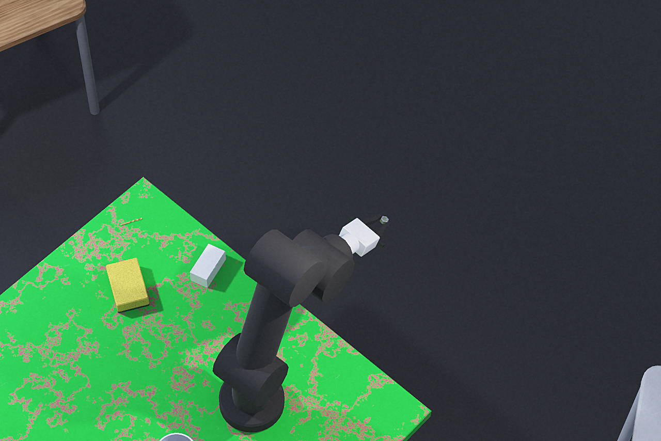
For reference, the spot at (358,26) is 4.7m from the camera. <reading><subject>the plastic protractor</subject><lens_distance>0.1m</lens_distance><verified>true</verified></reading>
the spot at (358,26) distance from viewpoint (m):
4.7
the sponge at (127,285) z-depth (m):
3.43
